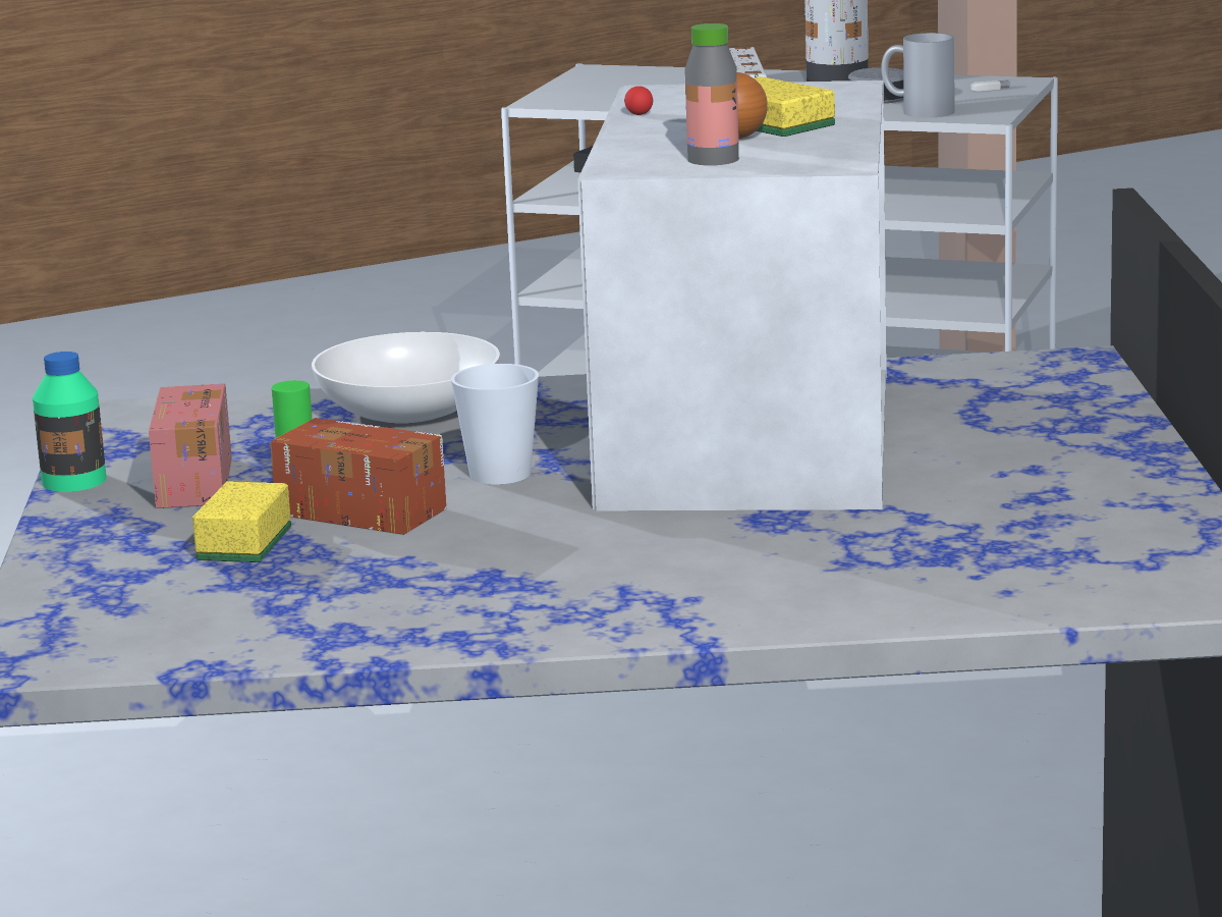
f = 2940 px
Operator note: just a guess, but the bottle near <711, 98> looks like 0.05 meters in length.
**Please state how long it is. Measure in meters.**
Approx. 0.11 meters

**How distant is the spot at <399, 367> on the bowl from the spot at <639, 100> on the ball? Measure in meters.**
Approx. 0.39 meters

